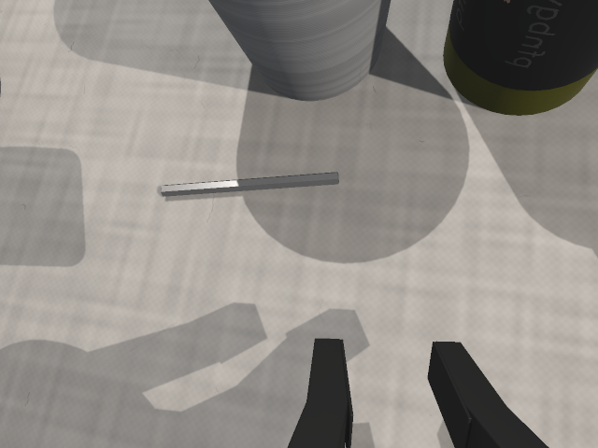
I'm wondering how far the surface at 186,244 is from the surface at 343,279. 0.059 m
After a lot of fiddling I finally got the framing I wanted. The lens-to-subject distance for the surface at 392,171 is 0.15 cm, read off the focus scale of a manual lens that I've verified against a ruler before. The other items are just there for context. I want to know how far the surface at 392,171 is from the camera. That 0.15 cm doesn't fit this picture. I'd estimate 0.15 m.
